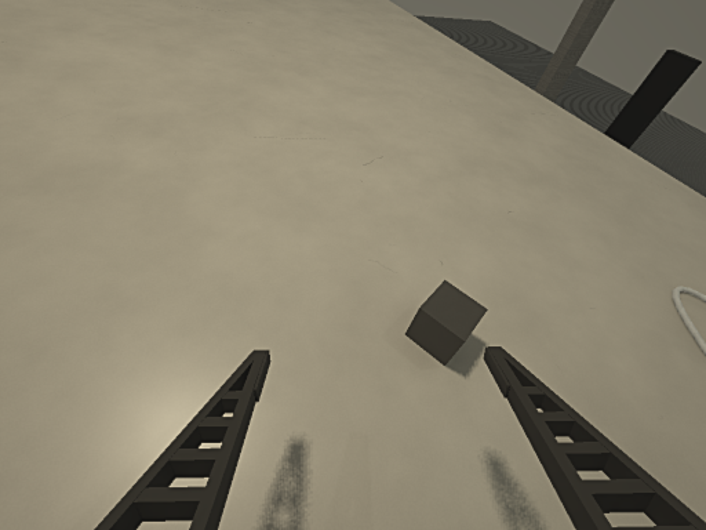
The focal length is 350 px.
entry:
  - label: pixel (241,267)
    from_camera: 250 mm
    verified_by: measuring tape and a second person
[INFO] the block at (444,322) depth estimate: 208 mm
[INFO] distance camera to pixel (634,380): 244 mm
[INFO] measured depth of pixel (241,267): 250 mm
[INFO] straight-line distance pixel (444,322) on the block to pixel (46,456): 209 mm
